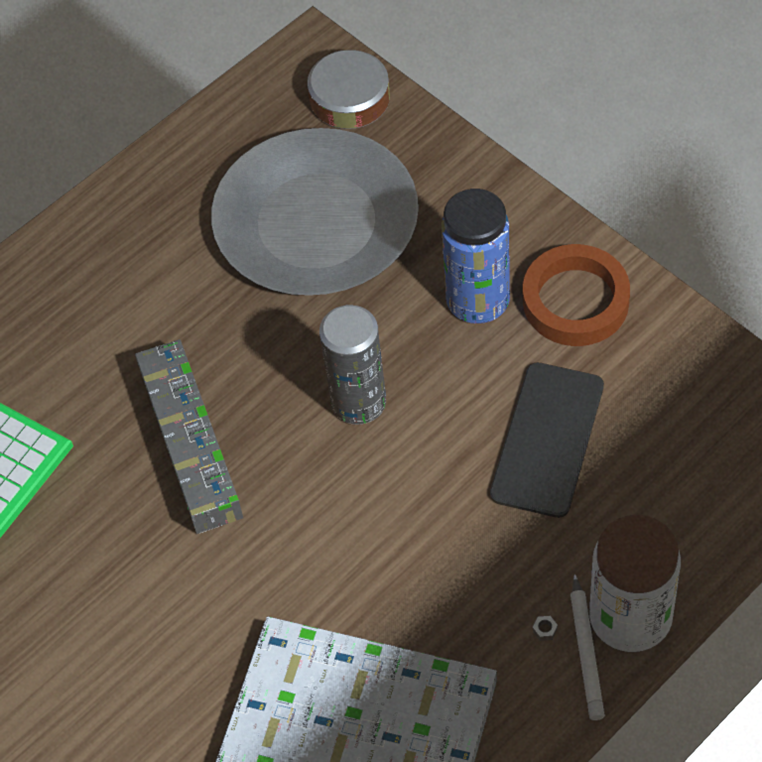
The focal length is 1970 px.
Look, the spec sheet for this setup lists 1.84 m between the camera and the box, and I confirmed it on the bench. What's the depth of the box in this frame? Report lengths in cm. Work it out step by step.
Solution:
Depth ≈ 184.0 cm (from the question)
There's nothing to calculate: the depth is 184.0 cm.
